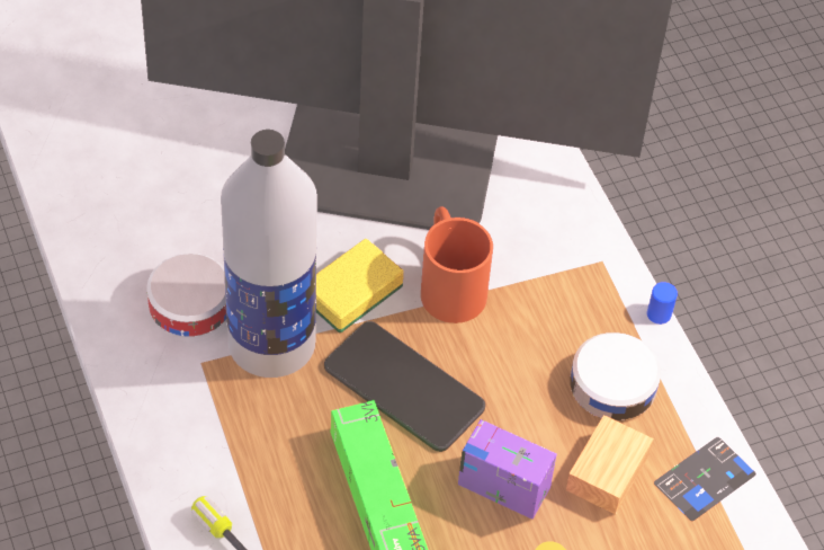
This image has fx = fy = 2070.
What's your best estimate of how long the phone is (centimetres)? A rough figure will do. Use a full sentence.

The overall length of the phone works out to 15 cm.

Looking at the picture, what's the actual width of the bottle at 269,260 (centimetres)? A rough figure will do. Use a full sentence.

The width across the bottle at 269,260 works out to 9 cm.

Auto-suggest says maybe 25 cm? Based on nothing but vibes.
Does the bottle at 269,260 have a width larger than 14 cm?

no

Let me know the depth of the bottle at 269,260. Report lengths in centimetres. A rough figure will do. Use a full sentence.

The camera depth at the bottle at 269,260 is 189 cm.

